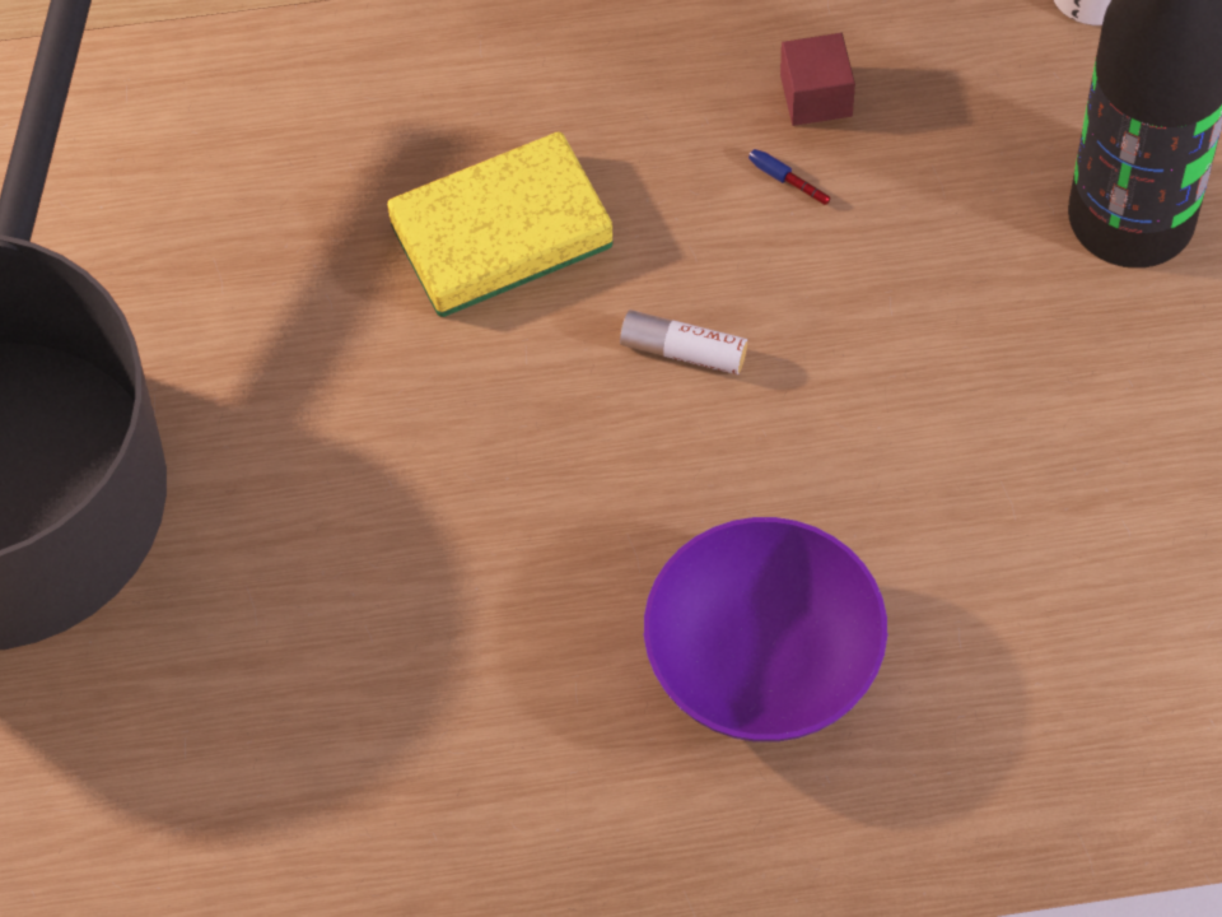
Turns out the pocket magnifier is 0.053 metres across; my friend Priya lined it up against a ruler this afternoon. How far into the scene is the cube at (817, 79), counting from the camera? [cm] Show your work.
Actual size ≈ 4.1 cm
Opposite edges: (783, 84), (852, 73)
Size in the image = √((852 − 783)² + (84 − 73)²) = 70 px
Focal length ≈ 3310 px
Depth = focal length × actual size / size in the image = 3310 × 4.1 / 70 = 193.9 cm
